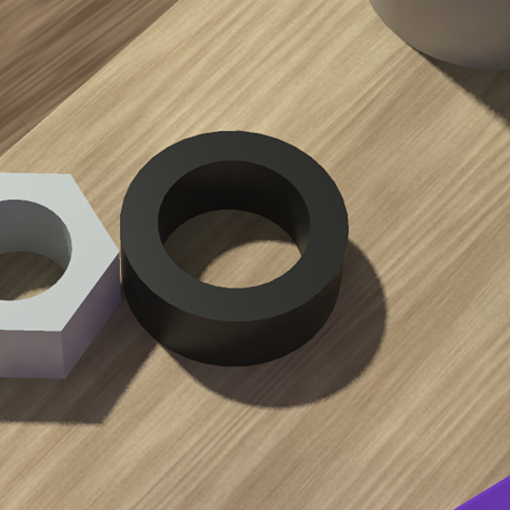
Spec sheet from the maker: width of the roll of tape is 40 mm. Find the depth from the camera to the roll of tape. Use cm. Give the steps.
True size = 4.0 cm, as given
Edge pixels: (121, 249), (346, 249)
Apparent size = 346 - 121 = 225 px
Focal length ≈ 1770 px
Distance from the camera = focal length * true size / apparent size = 1770 * 4.0 / 225 = 31.5 cm
